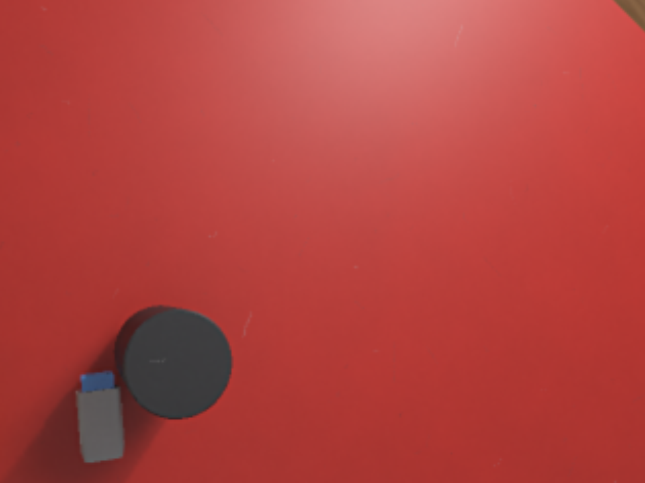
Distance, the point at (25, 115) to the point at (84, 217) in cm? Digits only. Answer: 6.9
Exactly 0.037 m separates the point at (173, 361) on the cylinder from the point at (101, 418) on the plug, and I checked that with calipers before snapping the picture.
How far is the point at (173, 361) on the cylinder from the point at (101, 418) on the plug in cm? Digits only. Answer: 3.7
